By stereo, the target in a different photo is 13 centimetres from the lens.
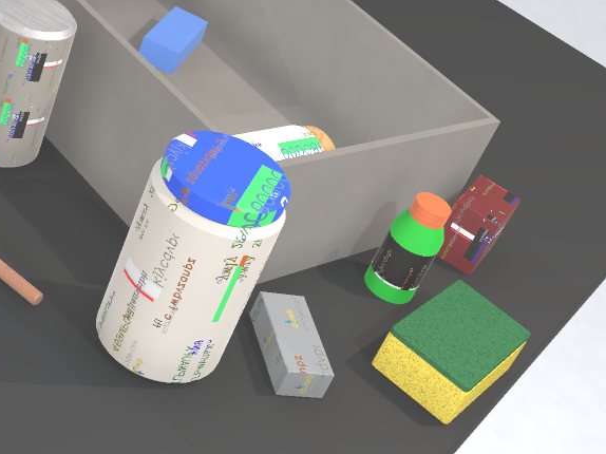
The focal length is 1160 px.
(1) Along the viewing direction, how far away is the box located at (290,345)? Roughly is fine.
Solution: The camera is 81 centimetres from the box located at (290,345).
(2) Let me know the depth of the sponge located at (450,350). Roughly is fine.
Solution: Estimated at 85 centimetres.
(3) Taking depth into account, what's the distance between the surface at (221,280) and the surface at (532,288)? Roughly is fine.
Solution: It comes to 41 centimetres.
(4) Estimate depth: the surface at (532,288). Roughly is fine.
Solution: That's 104 centimetres.
